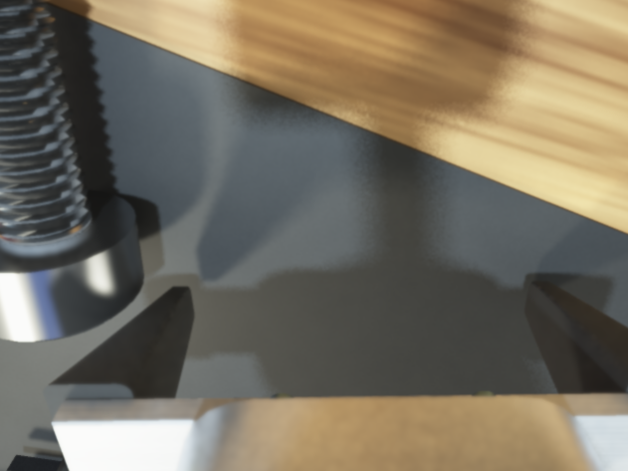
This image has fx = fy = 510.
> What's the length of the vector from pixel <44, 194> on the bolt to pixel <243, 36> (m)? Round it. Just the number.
0.05
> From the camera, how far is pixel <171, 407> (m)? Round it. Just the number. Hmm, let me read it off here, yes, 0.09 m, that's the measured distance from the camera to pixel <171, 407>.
0.09
